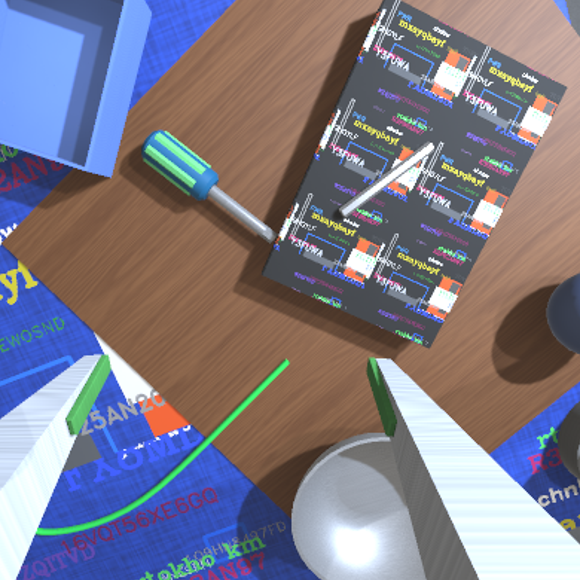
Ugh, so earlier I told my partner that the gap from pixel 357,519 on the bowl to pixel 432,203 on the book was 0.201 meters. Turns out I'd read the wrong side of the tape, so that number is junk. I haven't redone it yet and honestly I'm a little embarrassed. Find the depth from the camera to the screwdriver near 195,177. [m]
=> 0.298 meters
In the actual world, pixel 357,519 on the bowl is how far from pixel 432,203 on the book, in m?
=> 0.277 meters
